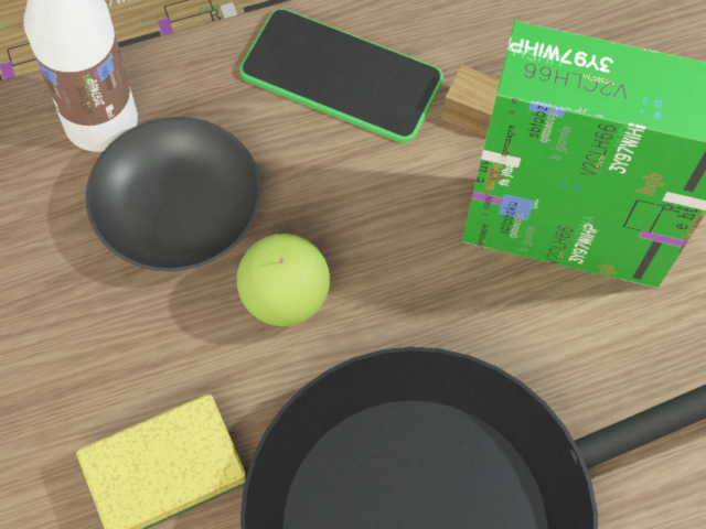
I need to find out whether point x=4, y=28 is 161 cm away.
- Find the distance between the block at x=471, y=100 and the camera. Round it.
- ~94 cm
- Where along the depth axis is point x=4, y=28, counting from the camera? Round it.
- ~186 cm
